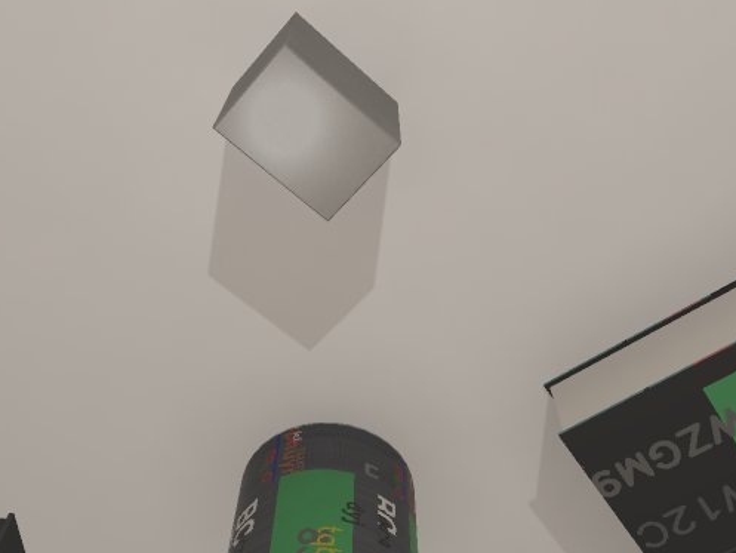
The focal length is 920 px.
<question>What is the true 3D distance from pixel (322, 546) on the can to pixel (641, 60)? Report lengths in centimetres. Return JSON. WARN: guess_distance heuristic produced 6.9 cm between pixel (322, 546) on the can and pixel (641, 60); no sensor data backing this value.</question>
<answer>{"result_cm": 17.7}</answer>
